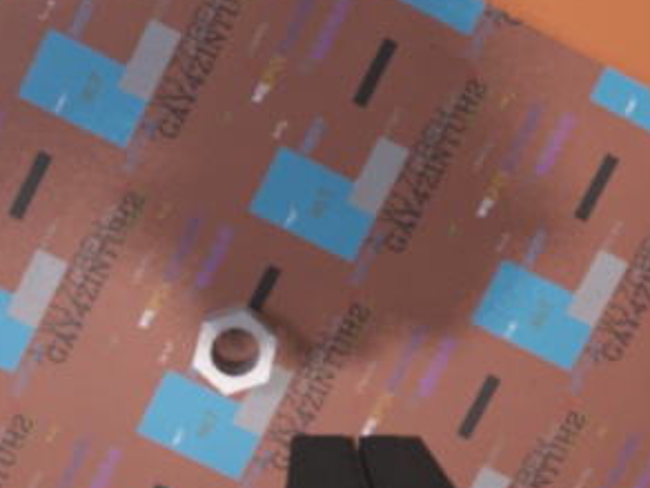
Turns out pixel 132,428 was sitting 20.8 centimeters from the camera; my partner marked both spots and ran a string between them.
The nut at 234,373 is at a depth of 20.3 centimeters.
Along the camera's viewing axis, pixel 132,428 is 20.8 centimeters out.
